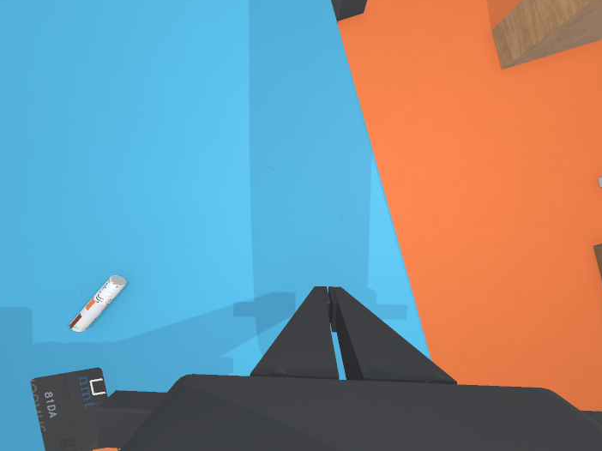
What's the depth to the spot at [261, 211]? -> 15.9 cm
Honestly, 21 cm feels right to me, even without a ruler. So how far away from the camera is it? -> 15.9 cm
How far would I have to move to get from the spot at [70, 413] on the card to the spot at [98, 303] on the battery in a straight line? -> 9.2 cm
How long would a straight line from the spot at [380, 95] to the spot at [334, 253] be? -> 98.7 cm
